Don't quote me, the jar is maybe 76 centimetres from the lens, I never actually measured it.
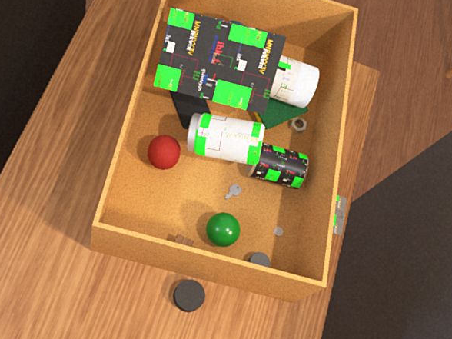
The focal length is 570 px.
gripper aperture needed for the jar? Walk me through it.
Depth ≈ 108.1 cm
Opposite edges: (221, 158), (228, 117)
Size in the image = √((228 - 221)² + (158 - 117)²) = 42 px
True size = depth × size in the image / focal length = 108.1 × 42 / 570 = 8.0 cm
